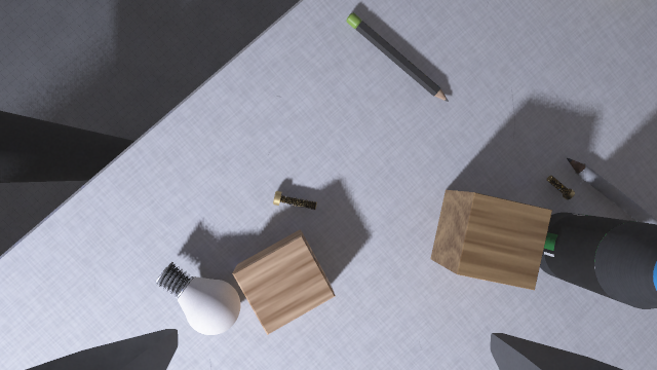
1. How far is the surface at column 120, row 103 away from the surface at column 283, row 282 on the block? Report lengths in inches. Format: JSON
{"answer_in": 37.5}
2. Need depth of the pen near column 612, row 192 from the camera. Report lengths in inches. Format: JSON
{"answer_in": 12.2}
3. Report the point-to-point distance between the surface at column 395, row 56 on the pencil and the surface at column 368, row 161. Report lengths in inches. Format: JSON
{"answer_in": 2.8}
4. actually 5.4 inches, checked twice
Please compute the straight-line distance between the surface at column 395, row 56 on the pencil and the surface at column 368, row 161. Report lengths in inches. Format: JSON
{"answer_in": 5.4}
